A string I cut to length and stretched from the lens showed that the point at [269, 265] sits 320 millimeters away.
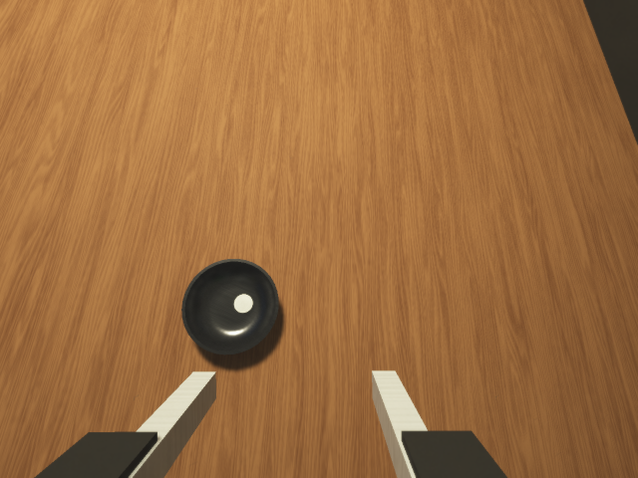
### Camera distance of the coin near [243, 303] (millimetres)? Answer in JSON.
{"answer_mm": 298}

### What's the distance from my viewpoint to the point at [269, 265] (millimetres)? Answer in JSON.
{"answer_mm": 320}

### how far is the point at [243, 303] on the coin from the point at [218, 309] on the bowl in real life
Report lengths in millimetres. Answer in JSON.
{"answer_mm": 26}

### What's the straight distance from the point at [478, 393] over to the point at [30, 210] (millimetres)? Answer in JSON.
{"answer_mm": 517}

